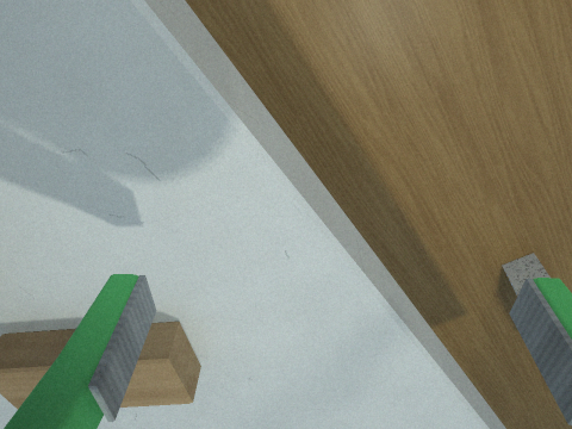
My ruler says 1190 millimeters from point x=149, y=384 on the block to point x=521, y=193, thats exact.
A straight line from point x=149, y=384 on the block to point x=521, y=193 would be 1190 millimeters long.
